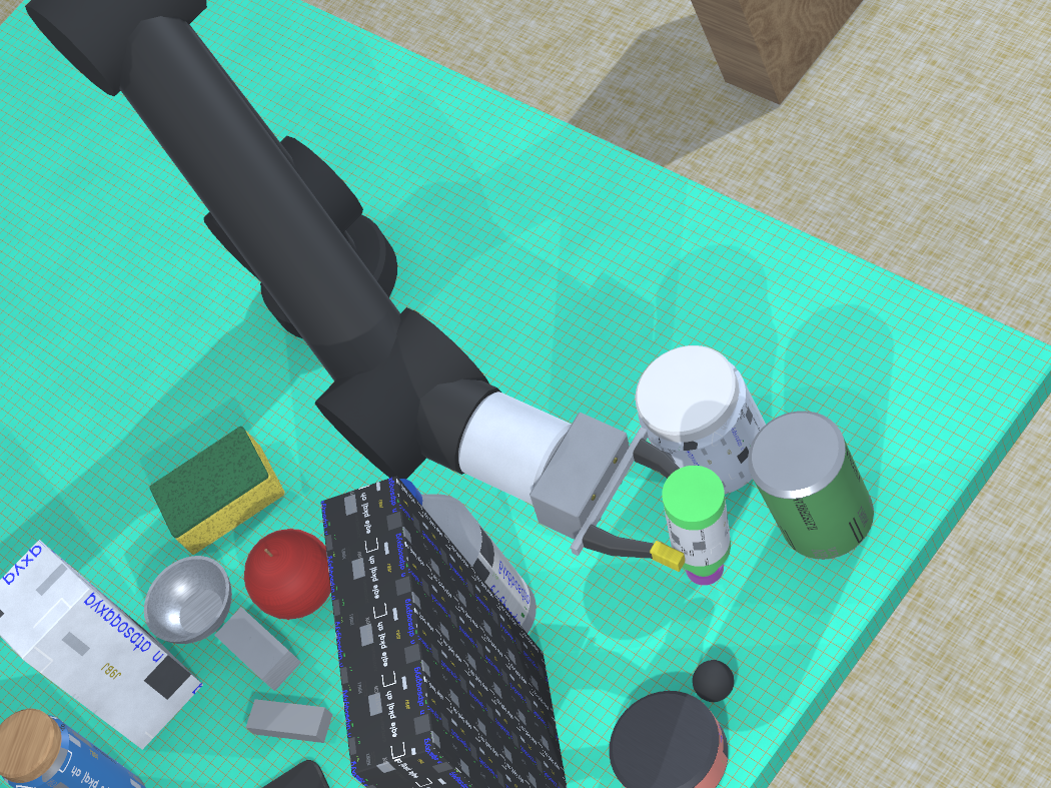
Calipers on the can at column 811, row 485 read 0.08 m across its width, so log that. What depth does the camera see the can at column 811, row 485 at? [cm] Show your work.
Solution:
Real span = 8.0 cm (from the question)
Edges: (768, 507), (855, 463)
Span in the image = √((855 - 768)² + (507 - 463)²) = 97 px
Focal length ≈ 2090 px
Distance = focal length · real span / span in the image = 2090 · 8.0 / 97 = 172.4 cm
